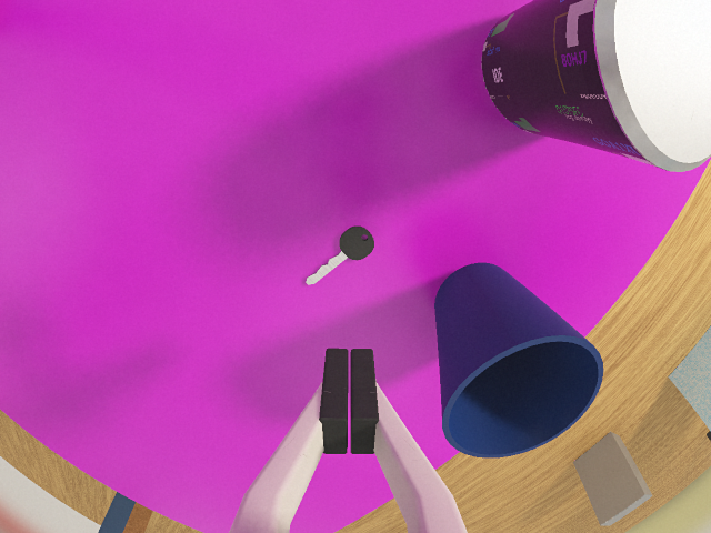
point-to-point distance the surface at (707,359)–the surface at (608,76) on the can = 1.91 m.
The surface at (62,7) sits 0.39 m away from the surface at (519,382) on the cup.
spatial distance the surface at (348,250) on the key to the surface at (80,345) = 0.27 m.
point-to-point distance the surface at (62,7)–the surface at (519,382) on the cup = 0.39 m.
